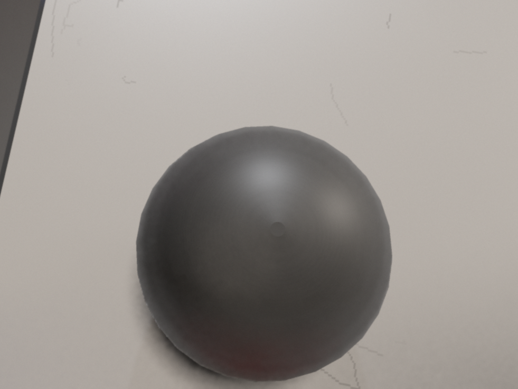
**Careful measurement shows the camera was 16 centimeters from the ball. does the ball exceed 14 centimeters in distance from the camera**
yes

